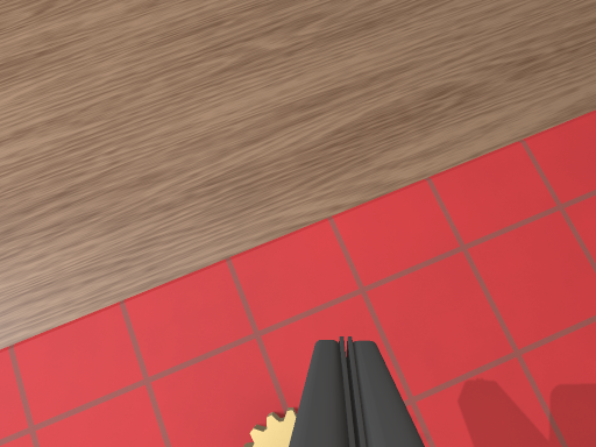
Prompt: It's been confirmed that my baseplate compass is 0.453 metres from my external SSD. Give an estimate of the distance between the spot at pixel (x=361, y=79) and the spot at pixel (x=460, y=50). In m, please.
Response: Approx. 0.21 metres

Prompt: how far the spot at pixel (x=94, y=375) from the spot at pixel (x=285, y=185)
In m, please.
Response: Approx. 0.732 metres

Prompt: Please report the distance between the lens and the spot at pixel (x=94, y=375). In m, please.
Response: Approx. 0.244 metres

